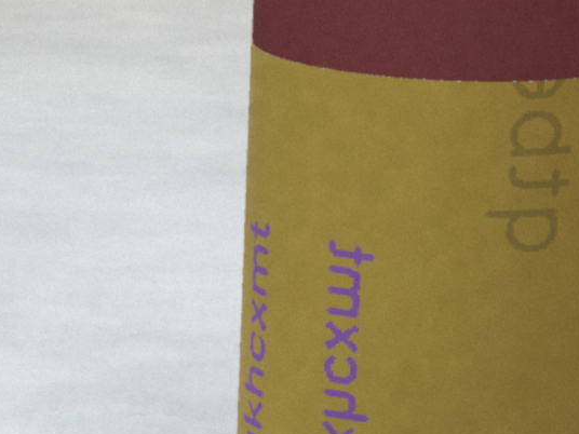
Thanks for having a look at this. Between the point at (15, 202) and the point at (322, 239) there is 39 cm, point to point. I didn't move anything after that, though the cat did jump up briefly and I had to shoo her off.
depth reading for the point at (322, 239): 85.1 cm
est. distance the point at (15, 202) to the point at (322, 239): 39 cm
